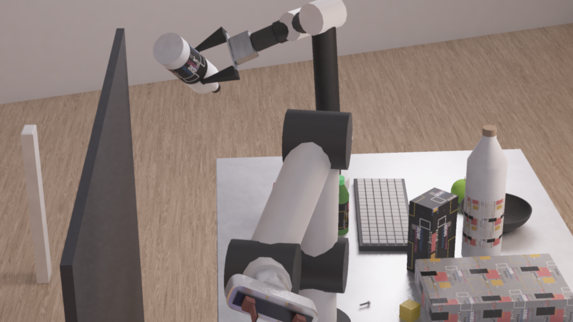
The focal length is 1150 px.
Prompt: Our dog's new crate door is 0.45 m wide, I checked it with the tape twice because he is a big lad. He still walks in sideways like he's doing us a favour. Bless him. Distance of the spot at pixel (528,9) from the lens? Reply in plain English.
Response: The z-distance from the camera to the spot at pixel (528,9) is 6.1 m.

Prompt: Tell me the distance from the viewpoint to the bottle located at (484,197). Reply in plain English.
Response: The z-distance from the camera to the bottle located at (484,197) is 2.49 m.

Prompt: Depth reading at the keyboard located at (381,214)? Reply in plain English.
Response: Along the camera's viewing axis, the keyboard located at (381,214) is 2.74 m out.

